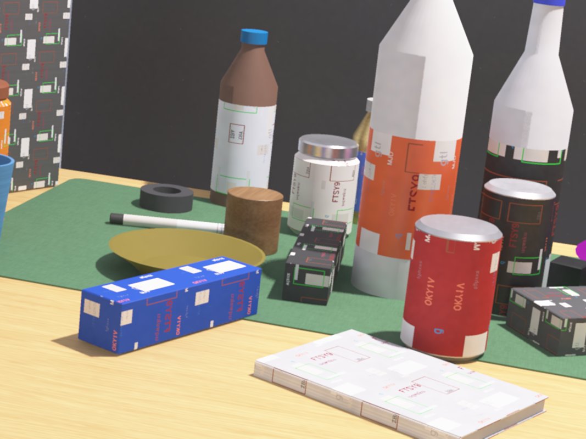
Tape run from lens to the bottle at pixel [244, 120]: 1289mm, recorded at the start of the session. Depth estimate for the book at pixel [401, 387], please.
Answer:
about 888mm
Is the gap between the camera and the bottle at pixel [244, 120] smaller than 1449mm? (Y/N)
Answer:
Y
